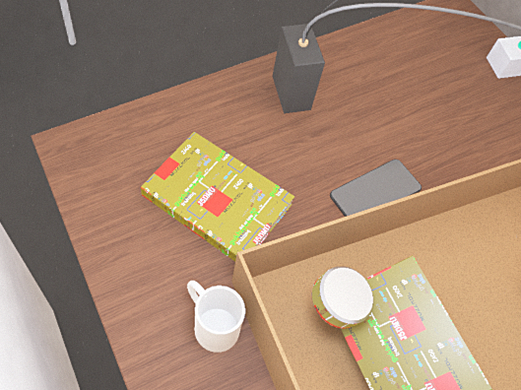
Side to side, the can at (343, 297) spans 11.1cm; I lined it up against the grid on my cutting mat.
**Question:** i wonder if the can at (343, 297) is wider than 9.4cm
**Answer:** yep

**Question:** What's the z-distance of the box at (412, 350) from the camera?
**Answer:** 102.7cm

